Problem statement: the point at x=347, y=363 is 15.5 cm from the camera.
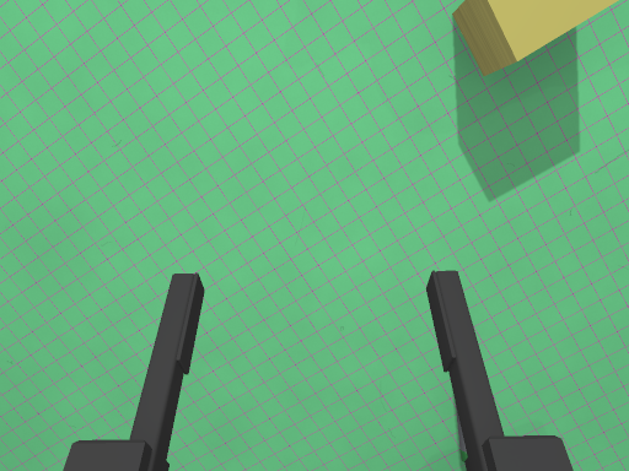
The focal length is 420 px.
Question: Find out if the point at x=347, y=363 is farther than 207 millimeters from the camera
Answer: No.

